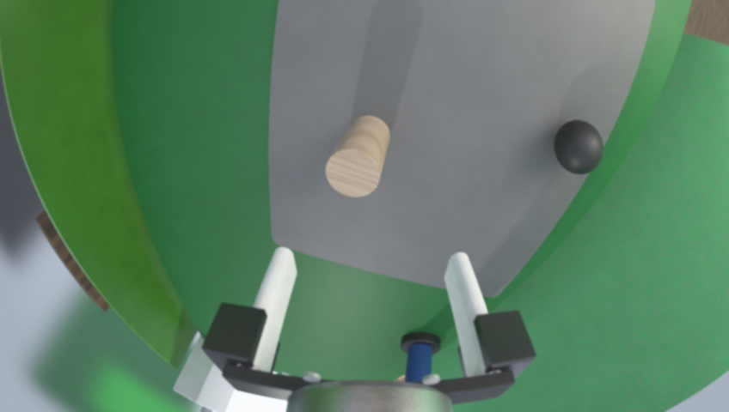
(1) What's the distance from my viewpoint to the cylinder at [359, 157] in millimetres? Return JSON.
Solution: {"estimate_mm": 204}
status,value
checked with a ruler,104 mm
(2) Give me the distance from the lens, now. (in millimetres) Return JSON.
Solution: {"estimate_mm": 104}
